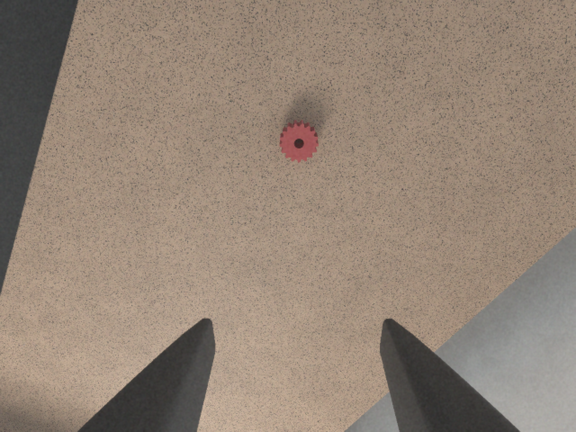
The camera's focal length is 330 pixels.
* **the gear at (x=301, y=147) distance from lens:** 40 cm
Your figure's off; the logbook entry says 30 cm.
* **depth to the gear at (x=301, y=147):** 30 cm
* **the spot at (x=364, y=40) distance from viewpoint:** 28 cm
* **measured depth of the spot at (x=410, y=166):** 32 cm
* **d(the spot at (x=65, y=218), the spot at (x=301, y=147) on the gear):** 26 cm
